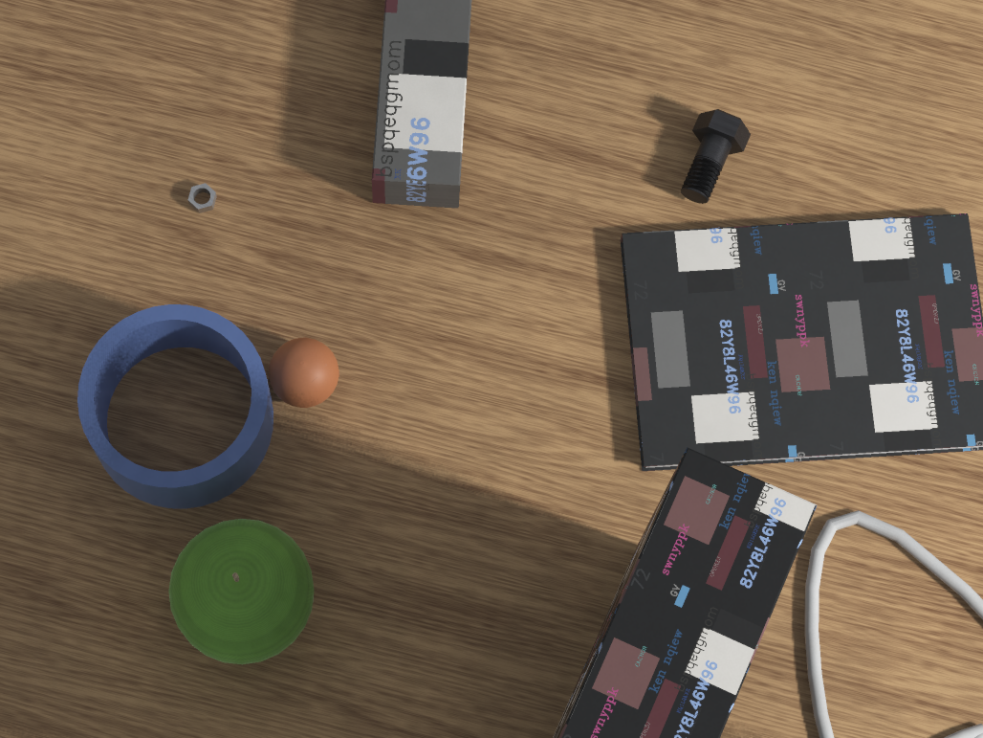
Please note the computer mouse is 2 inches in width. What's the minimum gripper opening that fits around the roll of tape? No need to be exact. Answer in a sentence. I'd say 4 inches.
